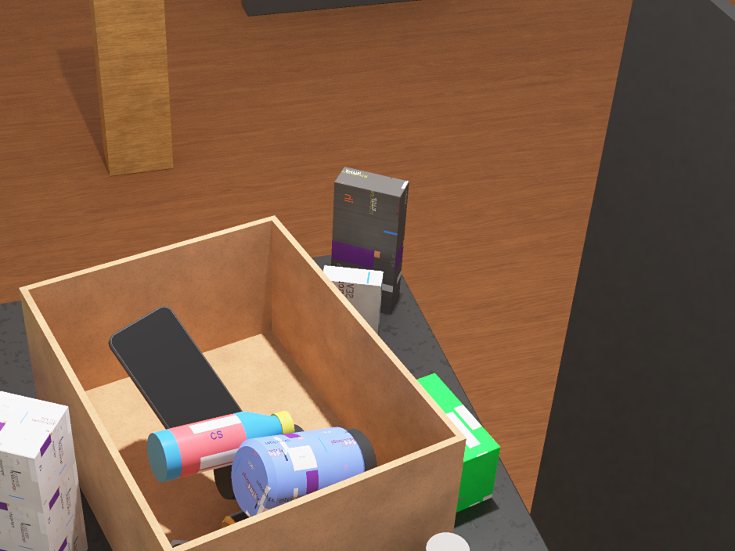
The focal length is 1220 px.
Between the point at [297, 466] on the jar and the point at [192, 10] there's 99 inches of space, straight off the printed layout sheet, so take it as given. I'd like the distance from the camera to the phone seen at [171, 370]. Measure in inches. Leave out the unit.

40.3

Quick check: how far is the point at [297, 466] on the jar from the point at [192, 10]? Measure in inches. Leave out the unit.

99

